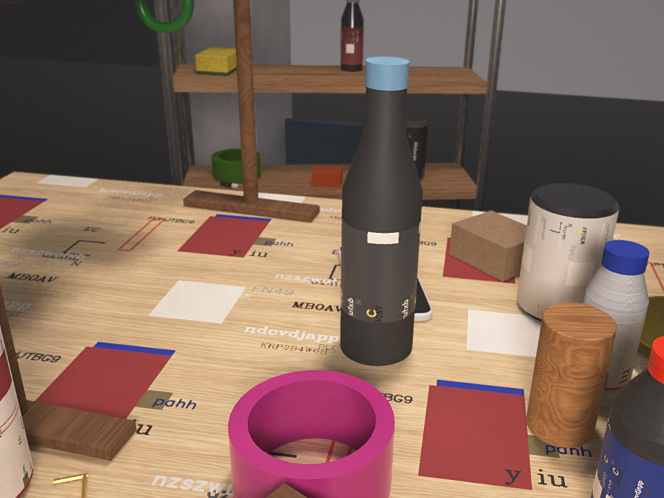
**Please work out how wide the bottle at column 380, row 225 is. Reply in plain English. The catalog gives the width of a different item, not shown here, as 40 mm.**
58 mm

